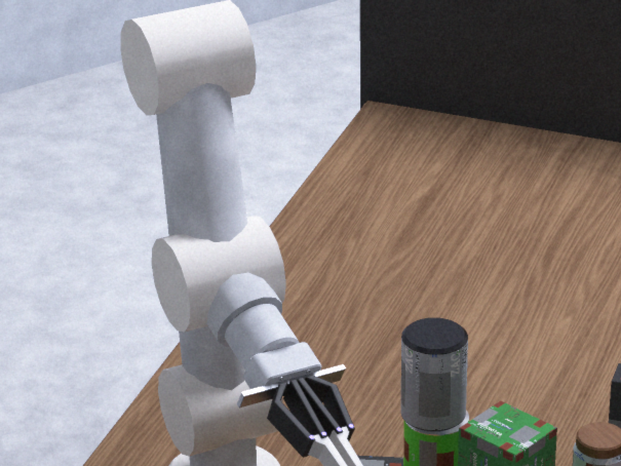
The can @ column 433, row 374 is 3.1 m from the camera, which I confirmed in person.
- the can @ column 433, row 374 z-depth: 3.1 m
